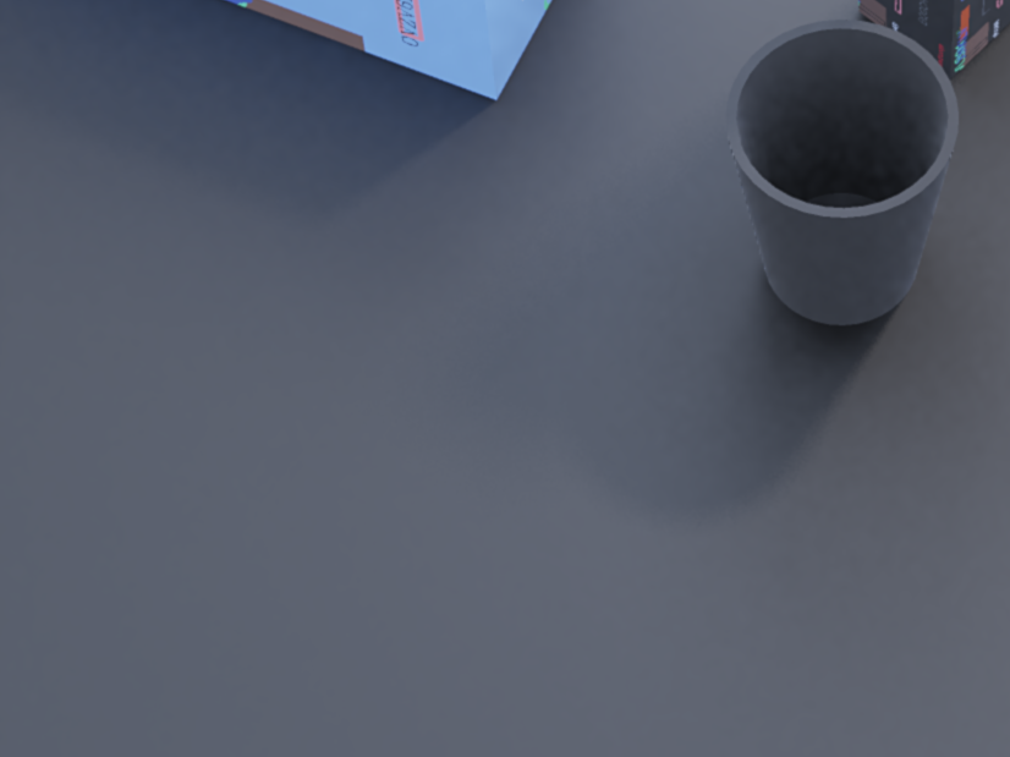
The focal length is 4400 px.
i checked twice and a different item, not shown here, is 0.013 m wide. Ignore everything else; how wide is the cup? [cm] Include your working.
Depth ≈ 122.4 cm
Endpoints: (728, 137), (936, 199)
Size in the image = sqrt((936 - 728)^2 + (199 - 137)^2) = 217 px
Actual size = depth * size in the image / focal length = 122.4 * 217 / 4400 = 6.0 cm
